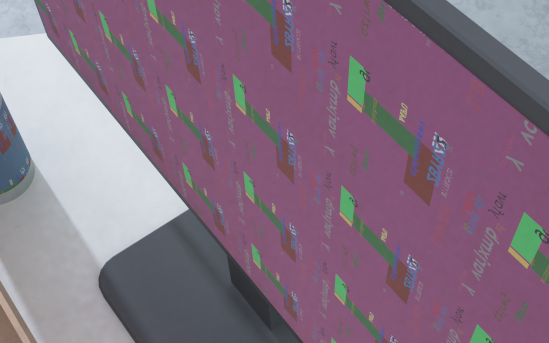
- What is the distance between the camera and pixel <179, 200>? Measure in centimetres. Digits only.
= 73.1
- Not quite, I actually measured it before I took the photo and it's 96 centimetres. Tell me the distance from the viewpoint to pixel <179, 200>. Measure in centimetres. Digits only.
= 96
